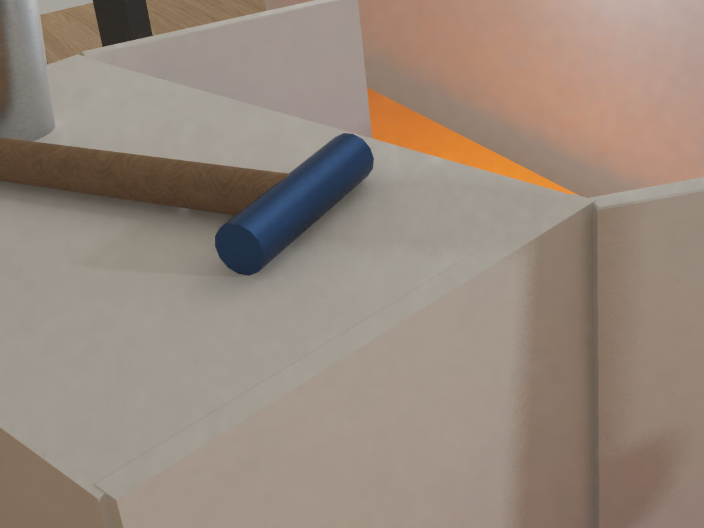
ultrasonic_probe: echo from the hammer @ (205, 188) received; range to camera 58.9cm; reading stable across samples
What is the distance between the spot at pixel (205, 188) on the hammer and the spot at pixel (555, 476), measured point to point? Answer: I get 23.8cm.
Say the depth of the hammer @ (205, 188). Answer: The depth is 58.9cm.
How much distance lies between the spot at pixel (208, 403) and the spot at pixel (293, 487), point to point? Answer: I get 5.1cm.
